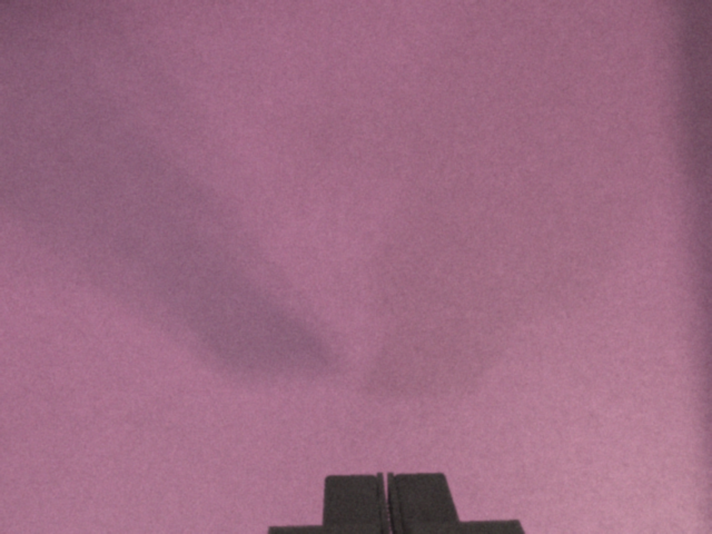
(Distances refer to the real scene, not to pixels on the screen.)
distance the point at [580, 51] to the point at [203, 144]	10.3 centimeters
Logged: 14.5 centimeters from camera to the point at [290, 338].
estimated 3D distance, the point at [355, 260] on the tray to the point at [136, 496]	9.8 centimeters
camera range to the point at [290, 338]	14.5 centimeters
